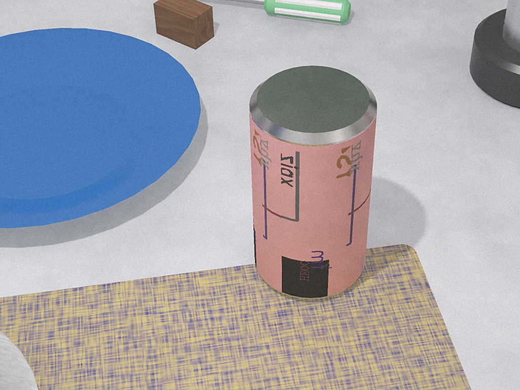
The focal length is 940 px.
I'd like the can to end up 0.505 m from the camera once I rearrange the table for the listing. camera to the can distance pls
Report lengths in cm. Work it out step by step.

Actual size ≈ 6.4 cm
Edge pixels: (252, 178), (371, 186)
Apparent size = √((371 − 252)² + (186 − 178)²) = 119 px
Depth = focal length × actual size / apparent size = 940 × 6.4 / 119 = 50.6 cm
